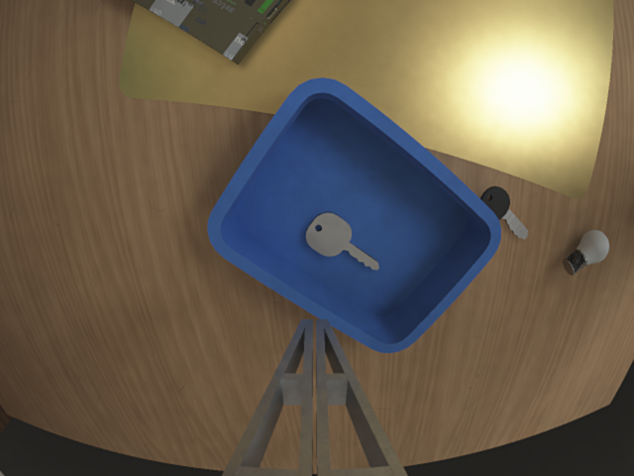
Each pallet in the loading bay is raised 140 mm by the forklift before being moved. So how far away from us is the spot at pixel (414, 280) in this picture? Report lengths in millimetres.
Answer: The depth is 196 mm.
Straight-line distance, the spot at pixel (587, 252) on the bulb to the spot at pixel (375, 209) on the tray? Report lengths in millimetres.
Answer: About 160 mm, straight-line.
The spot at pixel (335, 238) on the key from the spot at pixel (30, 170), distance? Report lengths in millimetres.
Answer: Somewhere around 228 mm.
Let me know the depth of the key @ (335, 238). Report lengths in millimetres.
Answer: 183 mm, roughly.
